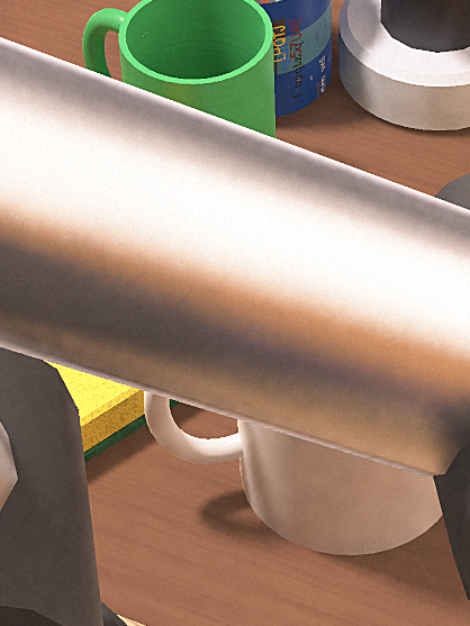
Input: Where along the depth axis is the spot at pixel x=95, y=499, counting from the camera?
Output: Roughly 87.2 cm from the viewpoint.
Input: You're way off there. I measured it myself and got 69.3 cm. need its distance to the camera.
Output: Based on your figure, 69.3 cm.
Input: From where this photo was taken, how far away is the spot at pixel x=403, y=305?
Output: It's 46.2 cm away.
